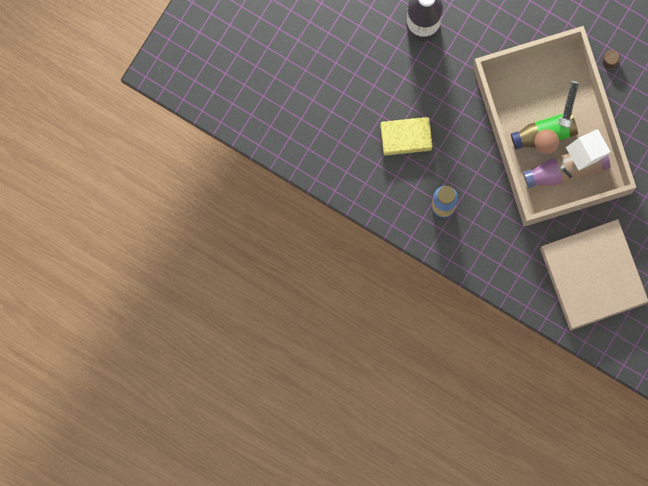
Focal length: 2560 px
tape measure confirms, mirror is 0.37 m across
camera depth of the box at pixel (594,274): 4.5 m
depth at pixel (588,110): 4.6 m
